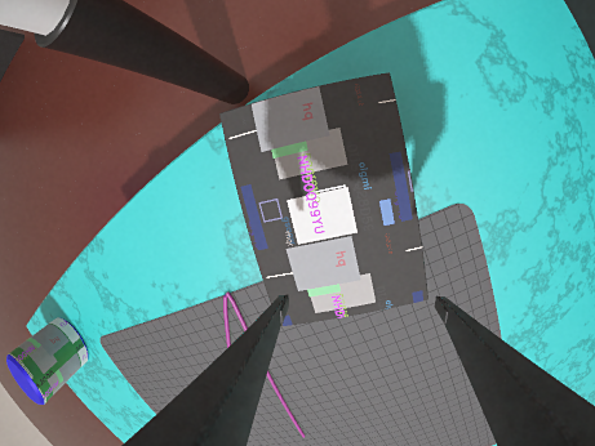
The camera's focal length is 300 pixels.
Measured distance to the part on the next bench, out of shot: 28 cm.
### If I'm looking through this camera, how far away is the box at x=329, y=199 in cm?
19 cm

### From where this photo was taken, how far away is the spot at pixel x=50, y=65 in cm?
86.8 cm

